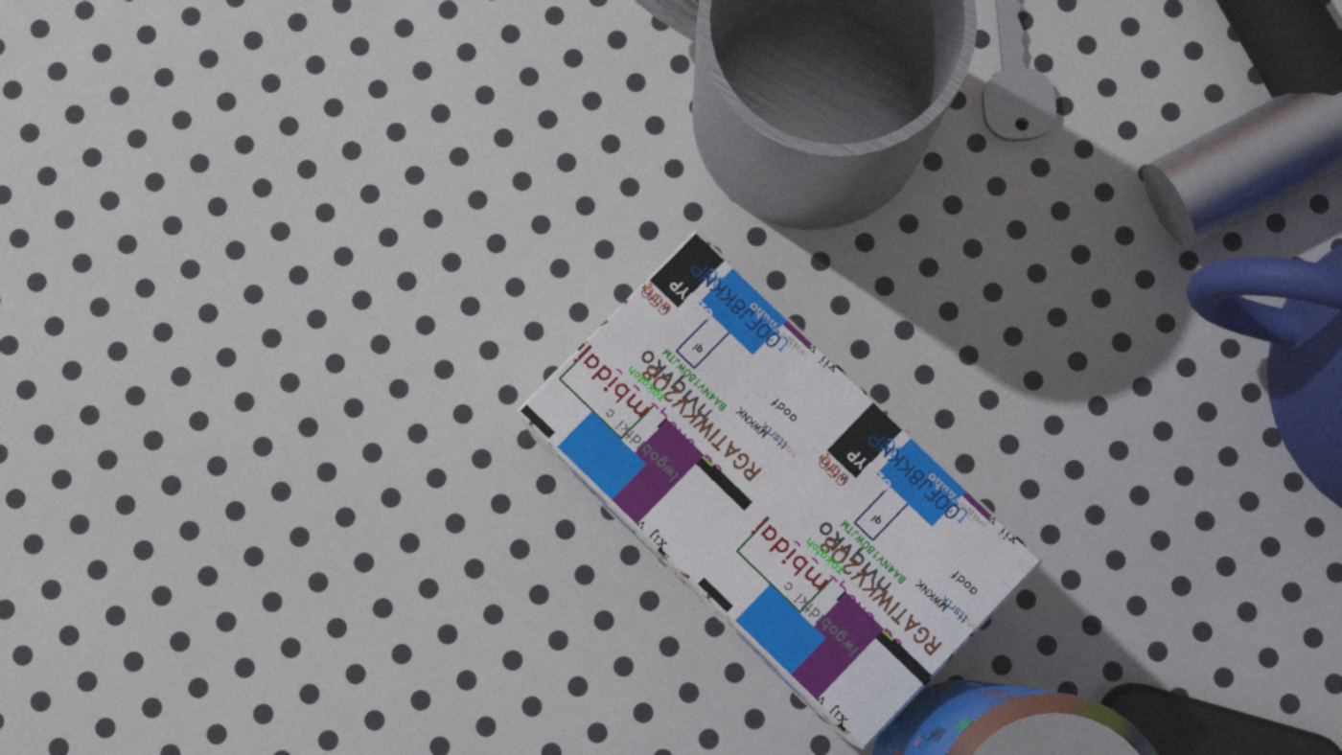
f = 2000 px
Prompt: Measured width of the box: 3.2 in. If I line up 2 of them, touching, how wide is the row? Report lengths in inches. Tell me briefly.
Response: That comes to 6.4 in.

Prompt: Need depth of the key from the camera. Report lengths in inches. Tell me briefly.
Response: The depth is 28.4 in.

